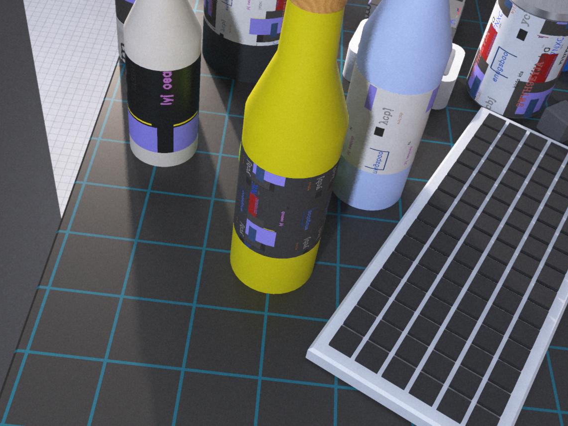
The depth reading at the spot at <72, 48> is 197 cm.
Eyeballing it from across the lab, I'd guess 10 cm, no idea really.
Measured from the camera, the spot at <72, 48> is 197 cm away.
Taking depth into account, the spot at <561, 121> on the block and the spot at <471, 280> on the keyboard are 20 cm apart.
